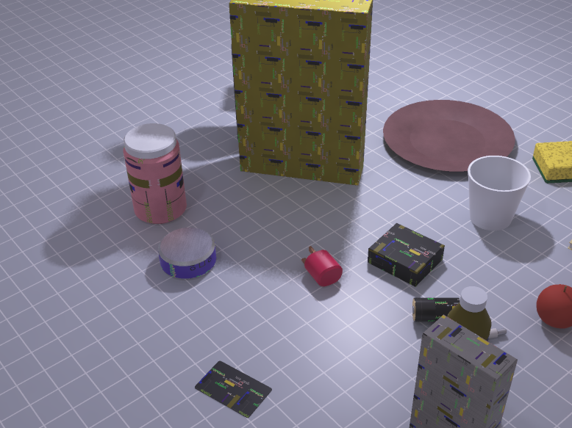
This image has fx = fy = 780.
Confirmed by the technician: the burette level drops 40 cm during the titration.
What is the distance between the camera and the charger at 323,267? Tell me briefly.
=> 111.4 cm from the camera.
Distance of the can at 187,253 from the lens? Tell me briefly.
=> The camera is 114.1 cm from the can at 187,253.
